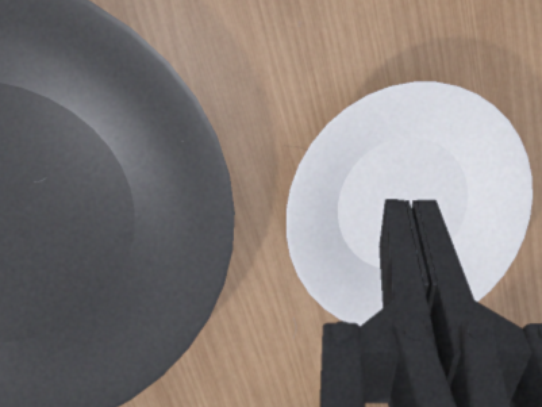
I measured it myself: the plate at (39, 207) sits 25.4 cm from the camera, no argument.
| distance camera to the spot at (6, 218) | 25.4 cm |
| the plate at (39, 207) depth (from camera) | 25.4 cm |
